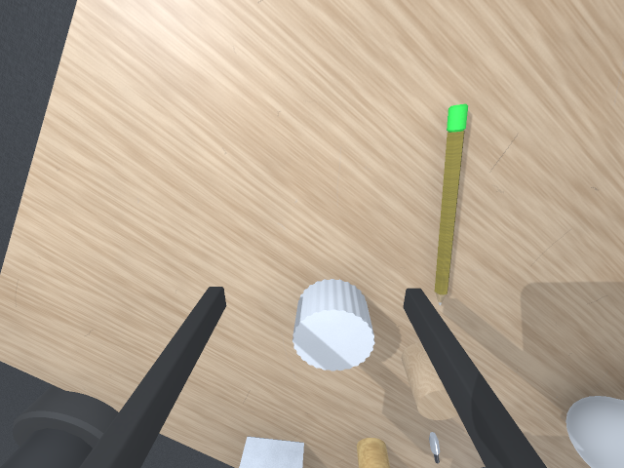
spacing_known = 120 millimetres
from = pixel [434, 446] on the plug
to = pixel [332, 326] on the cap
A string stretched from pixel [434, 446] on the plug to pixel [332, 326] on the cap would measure 120 millimetres.
